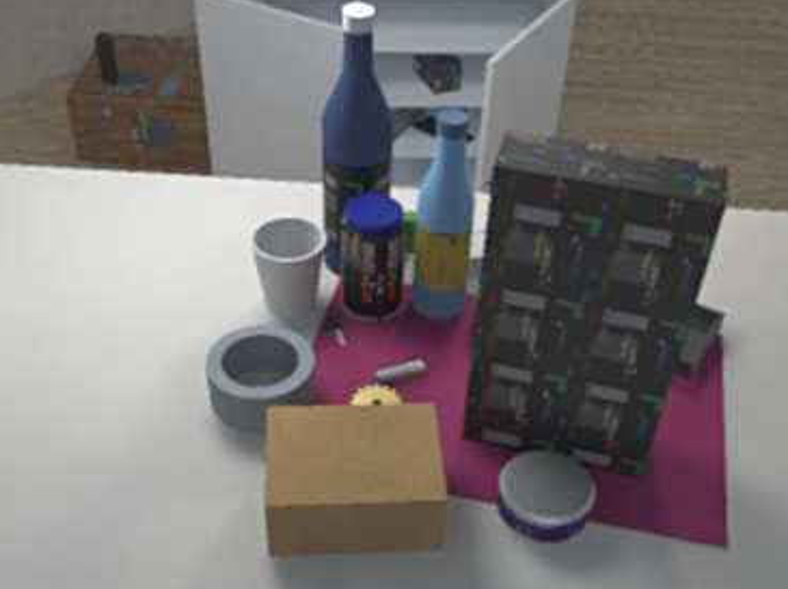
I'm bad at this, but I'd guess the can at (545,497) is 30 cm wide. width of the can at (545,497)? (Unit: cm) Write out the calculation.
Depth: about 88.4 cm
Edge pixels: (500, 485), (590, 508)
Size in the image = sqrt((590 - 500)^2 + (508 - 485)^2) = 93 px
Focal length: about 1010 px
Physical size = depth * size in the image / focal length = 88.4 * 93 / 1010 = 8.1 cm
